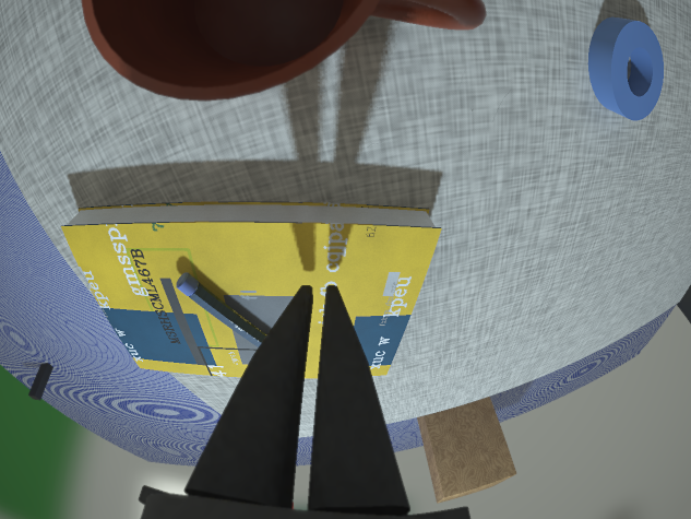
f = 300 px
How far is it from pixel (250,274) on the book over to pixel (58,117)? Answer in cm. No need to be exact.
approximately 15 cm
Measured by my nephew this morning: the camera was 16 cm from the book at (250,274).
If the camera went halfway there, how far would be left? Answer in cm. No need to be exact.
8 cm
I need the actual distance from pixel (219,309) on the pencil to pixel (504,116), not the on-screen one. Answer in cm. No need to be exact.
approximately 19 cm
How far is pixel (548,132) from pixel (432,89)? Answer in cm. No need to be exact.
approximately 8 cm
